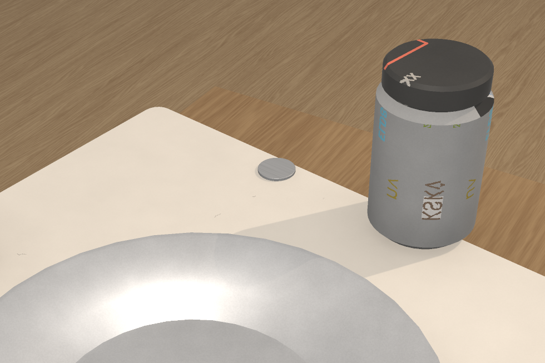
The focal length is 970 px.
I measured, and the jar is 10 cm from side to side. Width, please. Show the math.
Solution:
True span = 10.0 cm (from the question)
Answer: 10.0 cm
